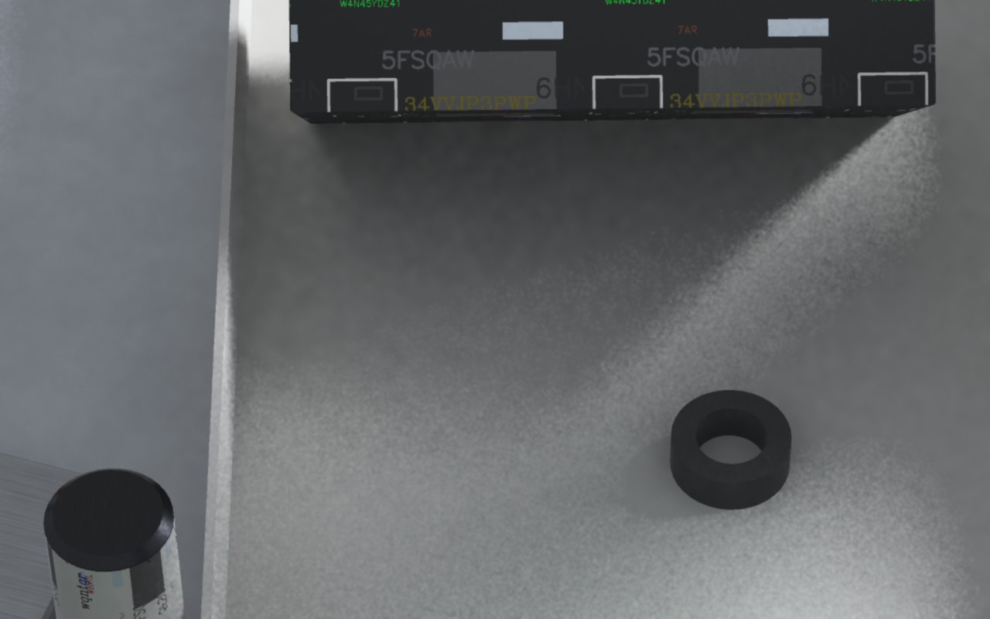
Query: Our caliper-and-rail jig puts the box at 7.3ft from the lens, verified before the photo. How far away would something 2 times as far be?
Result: 14.6ft.
